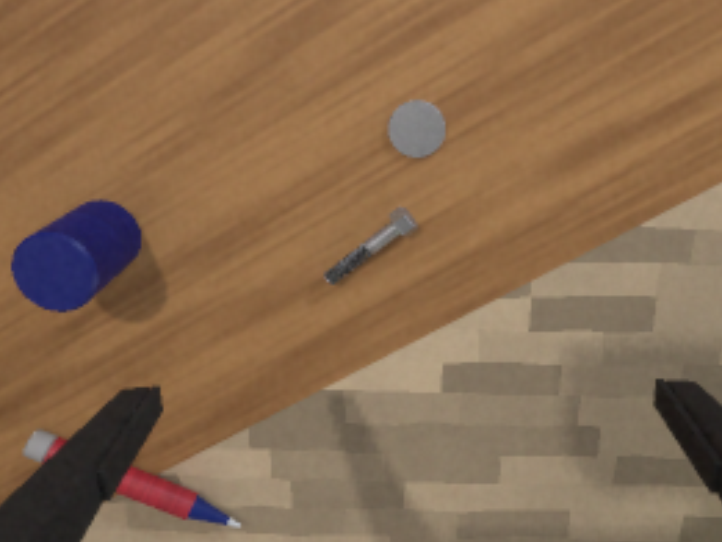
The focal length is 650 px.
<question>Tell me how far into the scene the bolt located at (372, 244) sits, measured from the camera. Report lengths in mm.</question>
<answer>232 millimetres</answer>
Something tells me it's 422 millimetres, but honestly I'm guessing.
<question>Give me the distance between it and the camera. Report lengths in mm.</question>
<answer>232 millimetres</answer>
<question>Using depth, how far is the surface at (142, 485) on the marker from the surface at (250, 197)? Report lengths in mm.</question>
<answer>130 millimetres</answer>
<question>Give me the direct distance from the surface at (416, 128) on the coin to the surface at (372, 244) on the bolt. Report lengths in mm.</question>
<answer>44 millimetres</answer>
